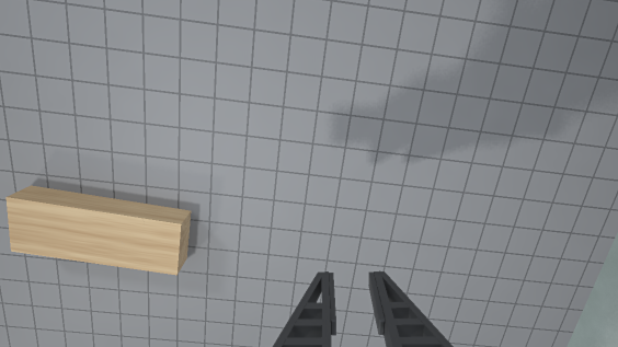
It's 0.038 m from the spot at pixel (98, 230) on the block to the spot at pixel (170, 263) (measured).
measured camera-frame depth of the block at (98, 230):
0.172 m
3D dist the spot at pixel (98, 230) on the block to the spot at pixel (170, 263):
0.038 m
